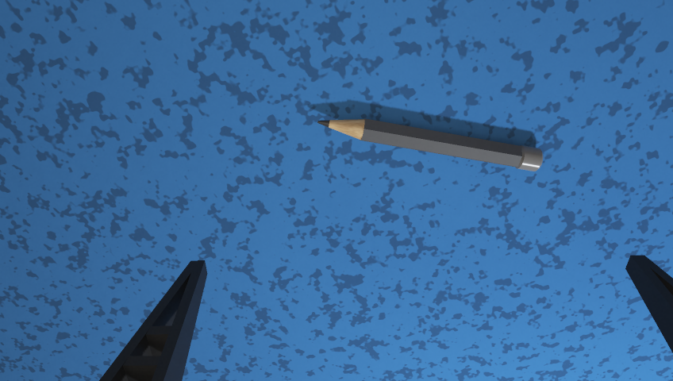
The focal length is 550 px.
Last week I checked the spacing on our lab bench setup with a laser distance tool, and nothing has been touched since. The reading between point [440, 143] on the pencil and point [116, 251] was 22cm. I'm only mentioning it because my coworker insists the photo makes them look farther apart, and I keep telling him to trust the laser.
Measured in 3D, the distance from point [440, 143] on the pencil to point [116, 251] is 22cm.
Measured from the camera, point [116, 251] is 36cm away.
